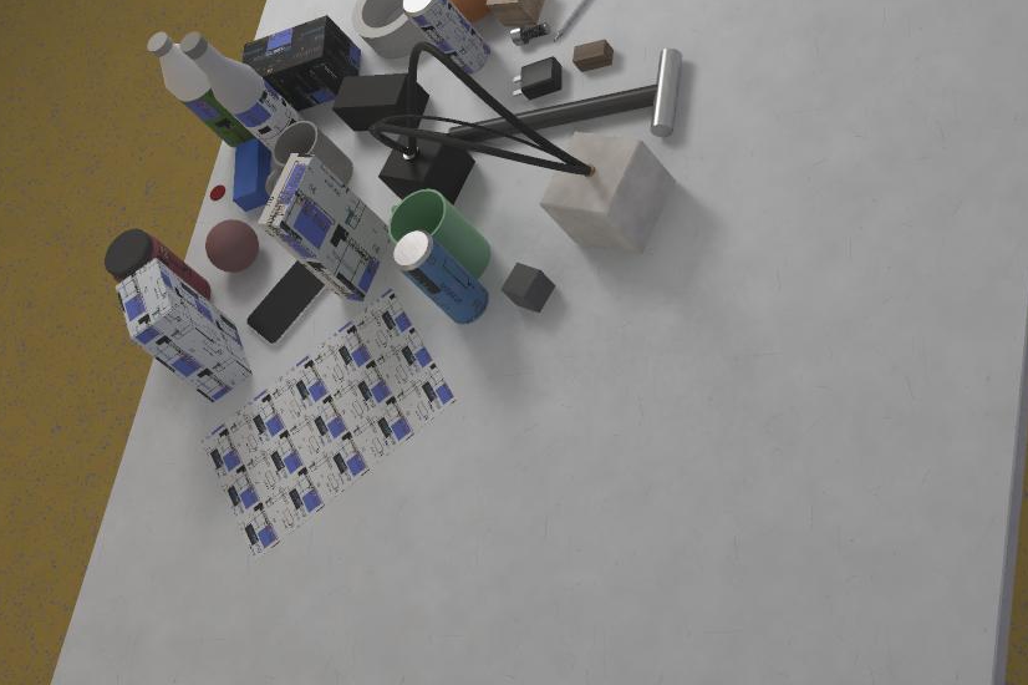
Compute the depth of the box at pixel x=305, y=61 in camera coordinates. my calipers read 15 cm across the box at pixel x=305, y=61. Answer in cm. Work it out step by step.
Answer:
Actual size: about 15.0 cm, as given
Edge pixels: (265, 80), (358, 47)
Size in pixels = sqrt((358 - 265)^2 + (80 - 47)^2) = 99 px
Focal length: about 2250 px
Depth = focal length * actual size / size in pixels = 2250 * 15.0 / 99 = 340.9 cm
